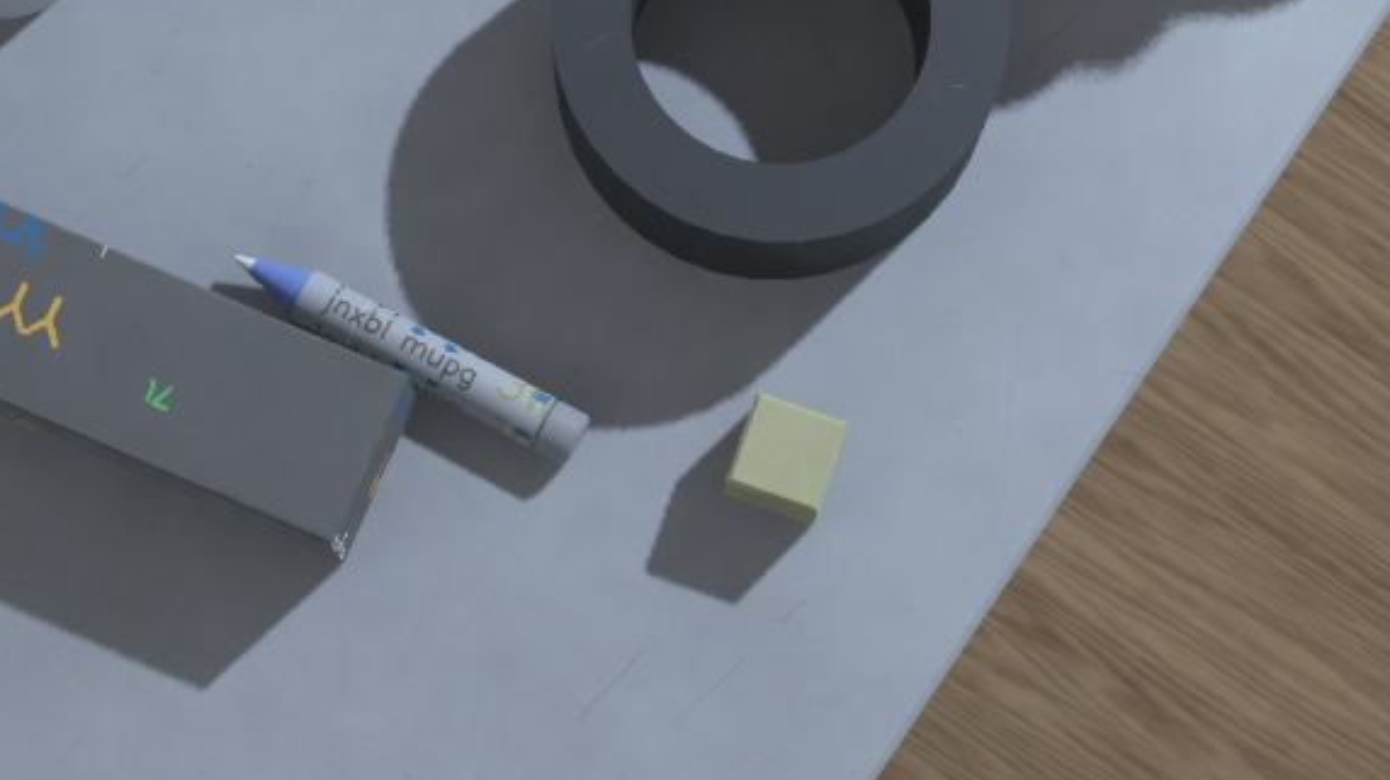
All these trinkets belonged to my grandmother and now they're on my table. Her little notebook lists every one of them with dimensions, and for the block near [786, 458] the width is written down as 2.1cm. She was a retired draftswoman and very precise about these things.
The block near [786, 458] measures 2.1cm across.
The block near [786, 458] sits 76.3cm from the camera.
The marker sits 77.6cm from the camera.
